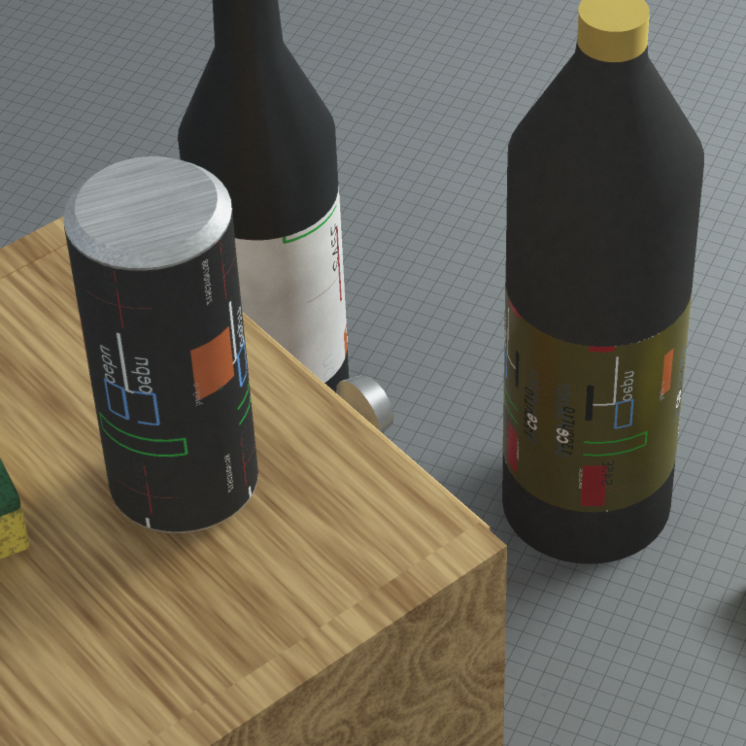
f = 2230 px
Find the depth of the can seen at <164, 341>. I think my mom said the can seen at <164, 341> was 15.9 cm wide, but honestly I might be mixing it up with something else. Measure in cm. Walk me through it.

Actual span ≈ 5.2 cm
Edges: (86, 353), (244, 336)
Apparent span = √((244 − 86)² + (353 − 336)²) = 159 px
Distance = focal length × actual span ÷ apparent span = 2230 × 5.2 ÷ 159 = 72.9 cm
